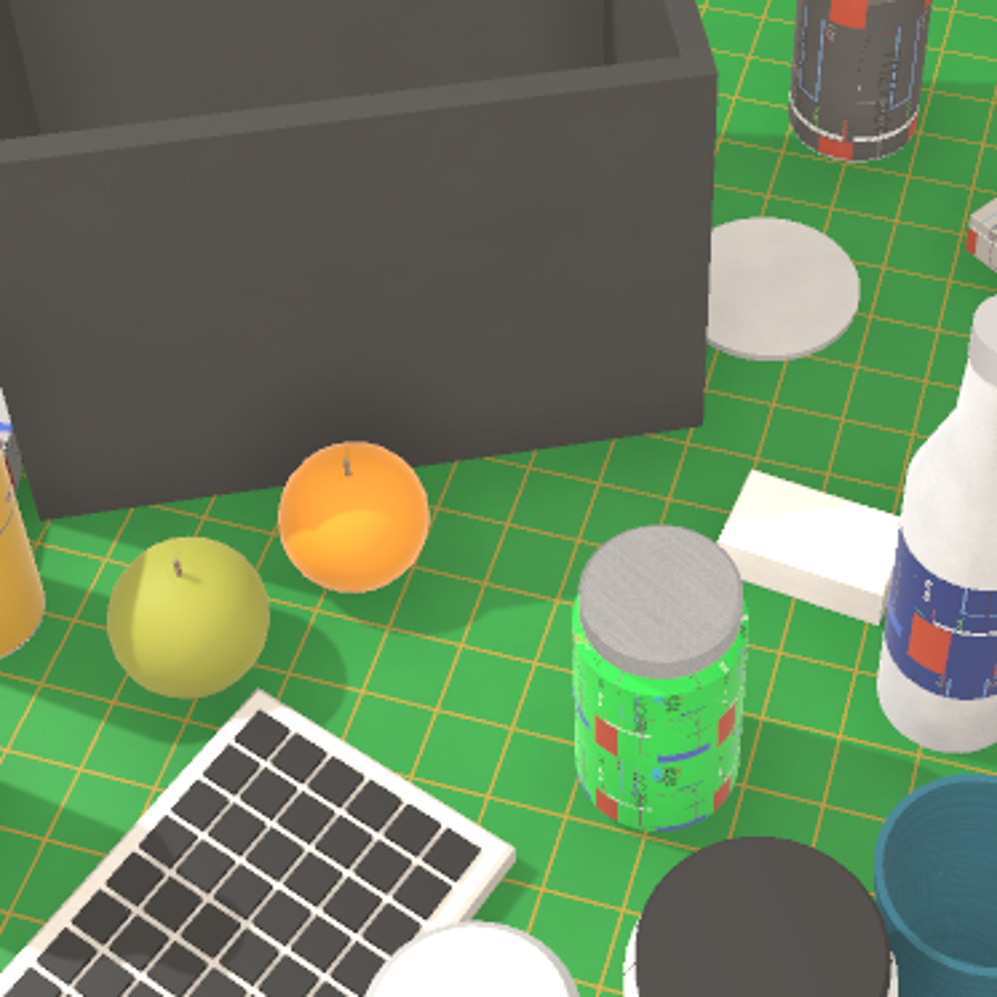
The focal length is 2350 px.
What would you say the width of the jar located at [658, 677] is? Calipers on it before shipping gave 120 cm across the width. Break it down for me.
120 cm can't be right, so I'll go by the picture.
Depth ≈ 87.3 cm
Edges: (576, 677), (744, 677)
Apparent span = 744 − 576 = 168 px
Physical span = depth × apparent span ÷ focal length = 87.3 × 168 ÷ 2350 = 6.2 cm
